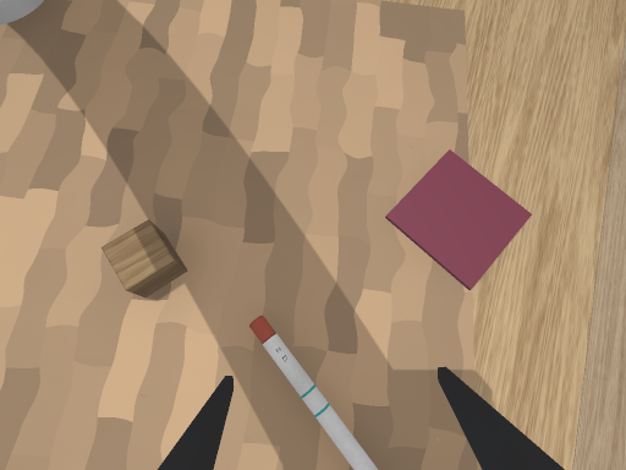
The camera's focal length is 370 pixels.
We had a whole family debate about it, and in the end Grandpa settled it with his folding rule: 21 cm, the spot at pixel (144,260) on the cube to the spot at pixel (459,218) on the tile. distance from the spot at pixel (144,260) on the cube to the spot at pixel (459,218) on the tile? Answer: I get 21 cm.
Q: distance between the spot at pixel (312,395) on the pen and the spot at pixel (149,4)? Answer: 33.7 cm
